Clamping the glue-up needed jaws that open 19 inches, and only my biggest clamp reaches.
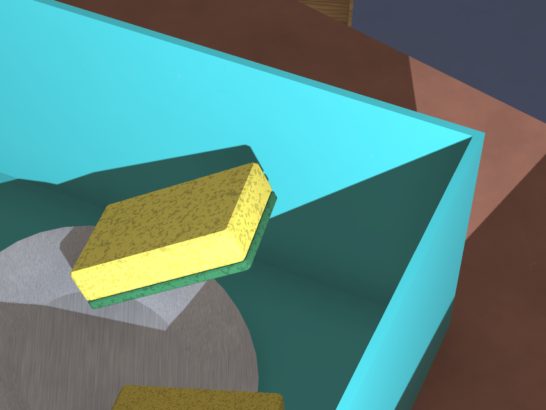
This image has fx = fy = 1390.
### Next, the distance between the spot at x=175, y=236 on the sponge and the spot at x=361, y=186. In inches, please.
Roughly 4.8 inches.

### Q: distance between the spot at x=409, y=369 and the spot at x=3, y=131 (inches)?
Roughly 13.3 inches.

